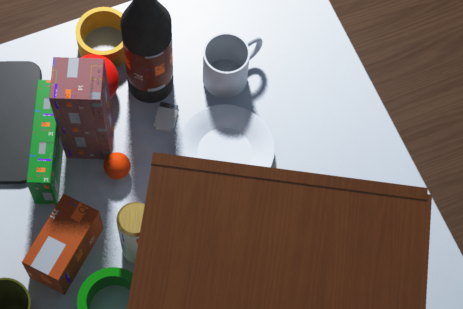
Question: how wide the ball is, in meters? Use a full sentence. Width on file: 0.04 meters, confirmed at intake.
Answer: The ball measures 0.04 meters across.

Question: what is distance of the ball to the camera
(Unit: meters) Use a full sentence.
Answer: Along the camera's viewing axis, the ball is 1.41 meters out.

